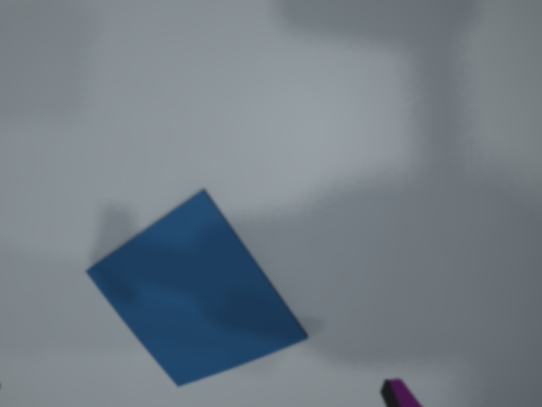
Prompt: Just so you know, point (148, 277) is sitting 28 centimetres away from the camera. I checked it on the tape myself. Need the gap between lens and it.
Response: 28 centimetres

